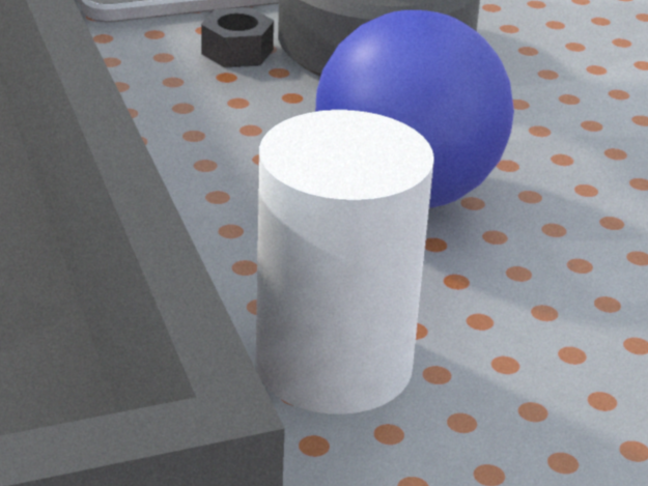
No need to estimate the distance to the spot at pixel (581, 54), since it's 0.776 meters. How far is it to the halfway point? It works out to 0.388 meters.
